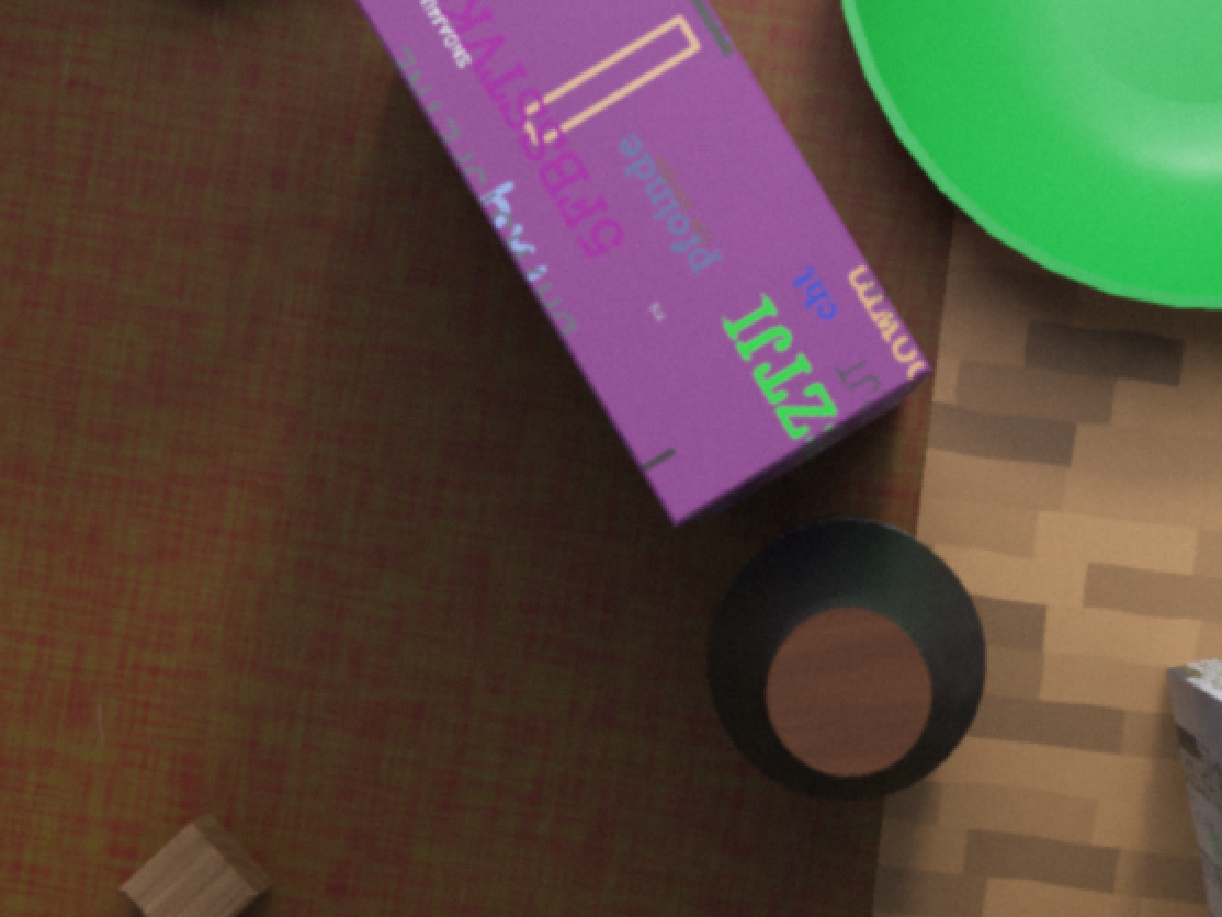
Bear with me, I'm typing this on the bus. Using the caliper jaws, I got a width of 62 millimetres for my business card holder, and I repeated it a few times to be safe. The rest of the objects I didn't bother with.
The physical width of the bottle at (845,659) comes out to 58 millimetres.
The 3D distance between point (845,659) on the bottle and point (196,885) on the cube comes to 275 millimetres.
